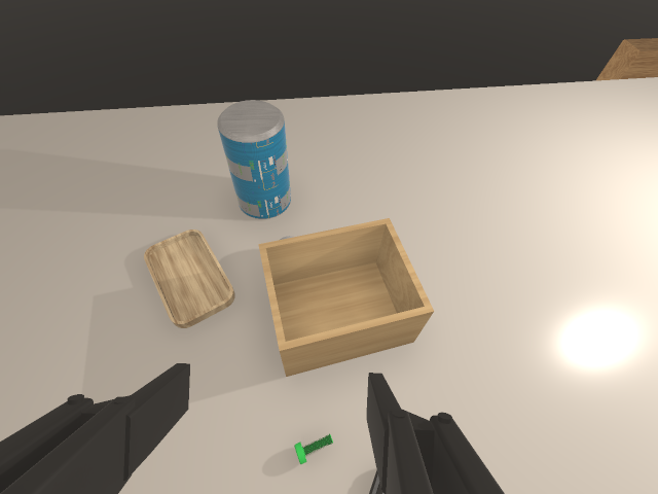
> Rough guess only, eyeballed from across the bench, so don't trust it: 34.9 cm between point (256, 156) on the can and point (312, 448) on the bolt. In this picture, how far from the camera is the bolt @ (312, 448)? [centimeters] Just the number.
28
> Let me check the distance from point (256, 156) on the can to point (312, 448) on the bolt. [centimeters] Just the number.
26.5
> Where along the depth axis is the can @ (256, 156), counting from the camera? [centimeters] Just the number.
34.4
